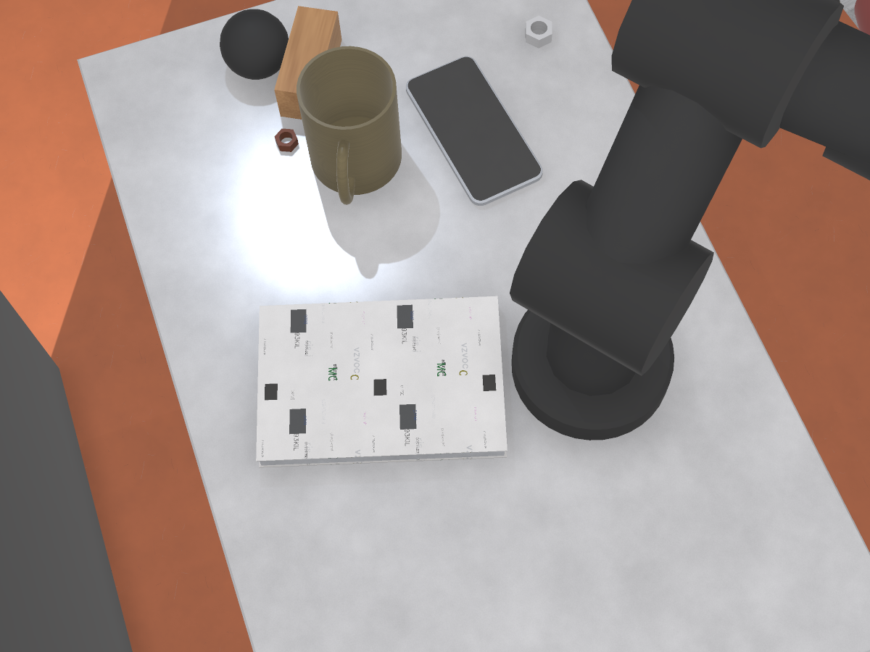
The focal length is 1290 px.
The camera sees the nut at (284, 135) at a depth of 123.1 cm.
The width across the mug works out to 8.5 cm.
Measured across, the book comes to 14.6 cm.
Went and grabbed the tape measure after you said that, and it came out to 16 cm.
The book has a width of 16 cm.
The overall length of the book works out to 23.1 cm.
